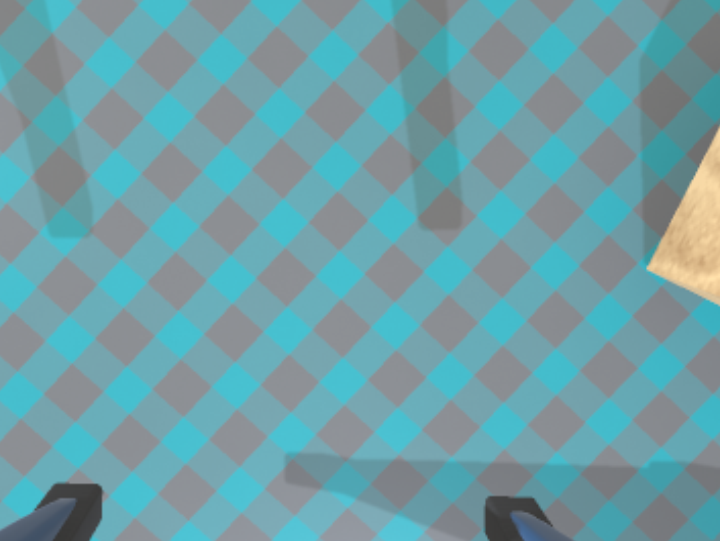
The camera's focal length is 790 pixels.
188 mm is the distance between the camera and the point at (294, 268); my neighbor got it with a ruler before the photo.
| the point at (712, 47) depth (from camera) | 189 mm. |
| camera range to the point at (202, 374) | 190 mm. |
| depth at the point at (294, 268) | 188 mm. |
